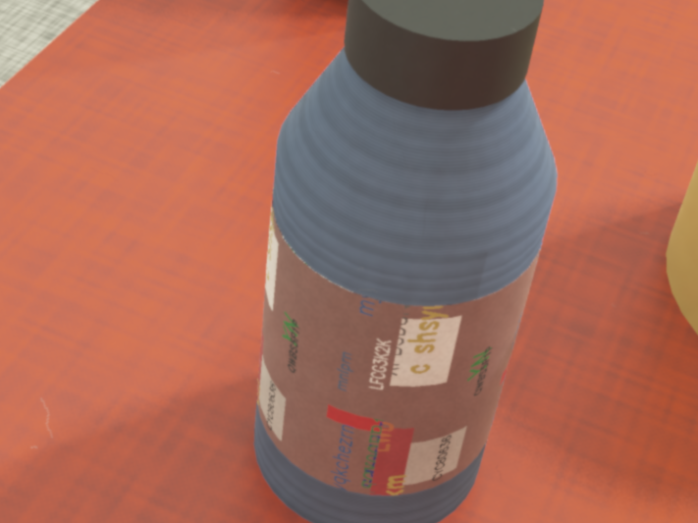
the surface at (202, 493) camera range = 27.4 cm
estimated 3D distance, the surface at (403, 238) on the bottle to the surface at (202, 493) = 8.8 cm
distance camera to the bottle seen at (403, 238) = 21.3 cm
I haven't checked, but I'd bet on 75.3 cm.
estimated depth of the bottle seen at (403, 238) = 21.3 cm
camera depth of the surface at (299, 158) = 22 cm
